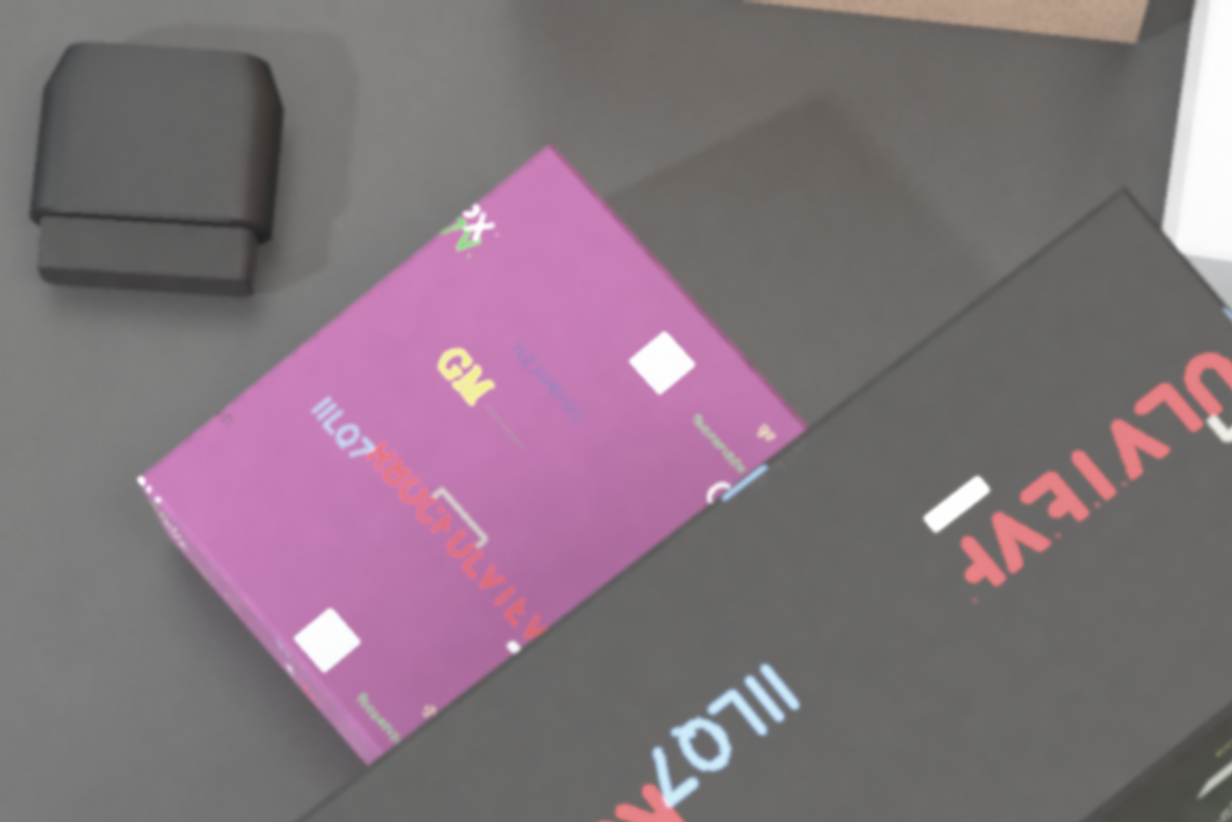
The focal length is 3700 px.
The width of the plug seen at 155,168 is 1.3 in.
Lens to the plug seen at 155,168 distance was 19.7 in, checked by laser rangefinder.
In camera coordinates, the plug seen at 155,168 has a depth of 19.7 in.
